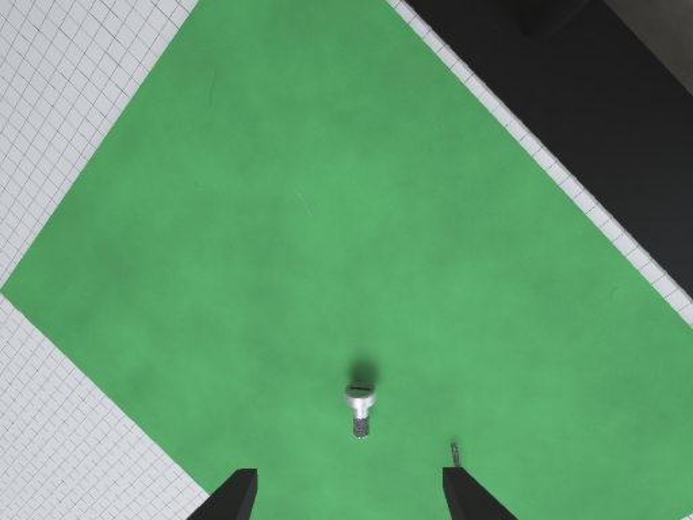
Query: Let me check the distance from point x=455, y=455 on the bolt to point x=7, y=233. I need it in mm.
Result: 331 mm
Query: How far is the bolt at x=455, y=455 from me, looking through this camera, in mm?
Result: 273 mm
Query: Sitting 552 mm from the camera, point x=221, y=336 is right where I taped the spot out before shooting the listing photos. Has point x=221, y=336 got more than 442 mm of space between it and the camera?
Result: Yes
